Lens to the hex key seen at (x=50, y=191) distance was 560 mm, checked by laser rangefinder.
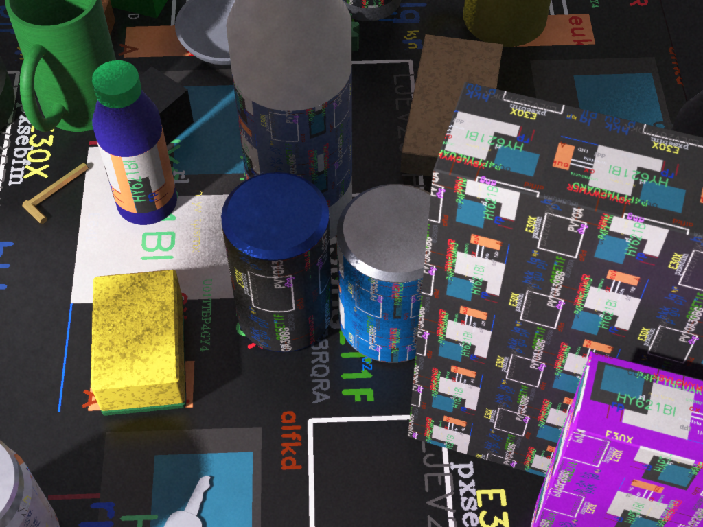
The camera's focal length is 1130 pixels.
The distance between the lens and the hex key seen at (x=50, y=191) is 560 mm.
